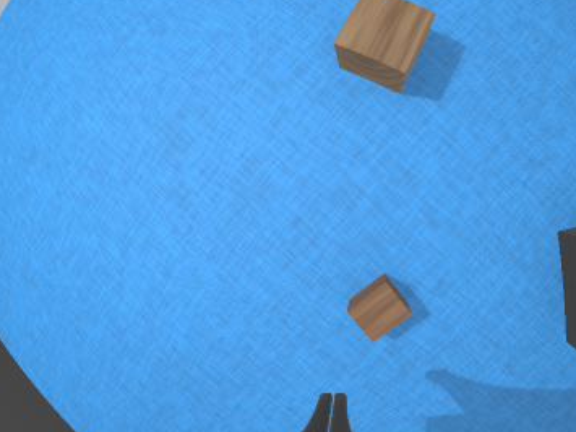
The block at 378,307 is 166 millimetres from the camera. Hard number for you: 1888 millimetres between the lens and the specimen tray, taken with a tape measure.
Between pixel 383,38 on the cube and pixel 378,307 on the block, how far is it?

~123 millimetres

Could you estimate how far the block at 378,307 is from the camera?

166 millimetres

